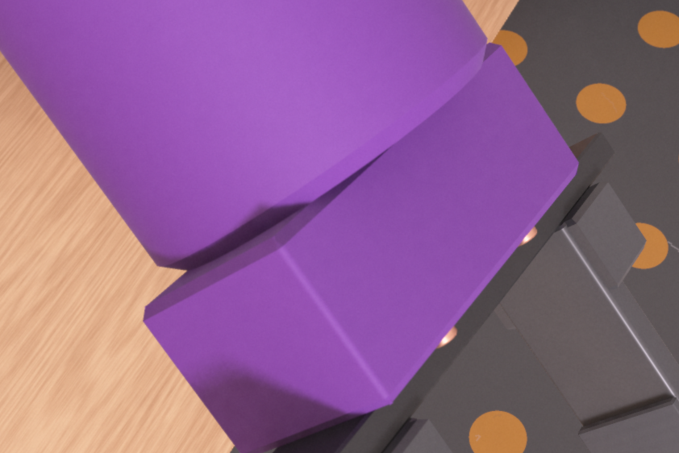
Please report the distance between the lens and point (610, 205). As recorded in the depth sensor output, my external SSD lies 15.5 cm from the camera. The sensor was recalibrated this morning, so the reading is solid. 26.1 cm
